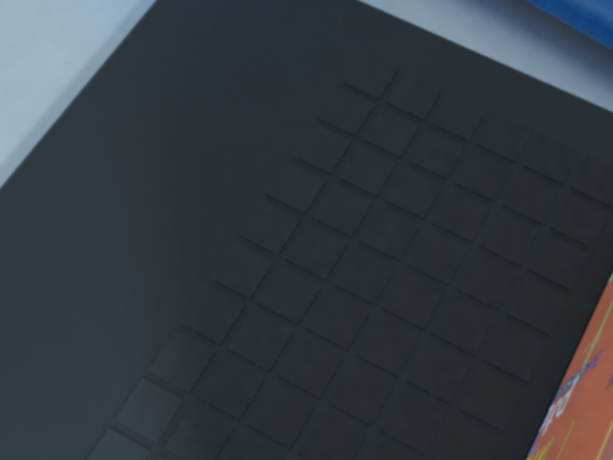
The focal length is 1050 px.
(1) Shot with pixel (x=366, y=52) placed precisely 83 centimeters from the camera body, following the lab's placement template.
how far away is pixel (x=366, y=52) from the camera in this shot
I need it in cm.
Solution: 83 centimeters
